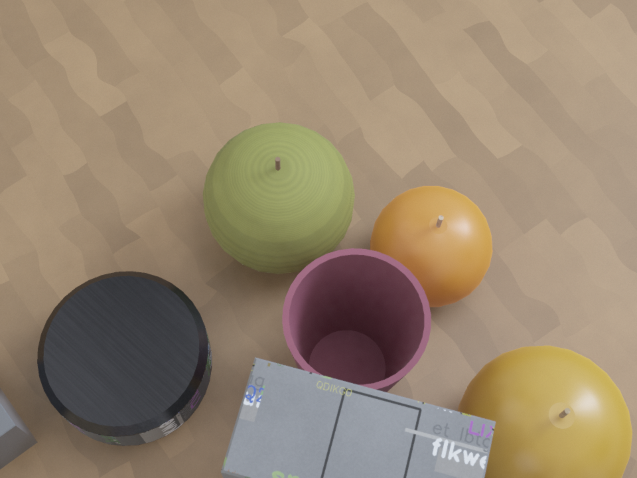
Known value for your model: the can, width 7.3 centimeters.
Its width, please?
The answer is 7.3 centimeters.

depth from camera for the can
The camera is 43.8 centimeters from the can.

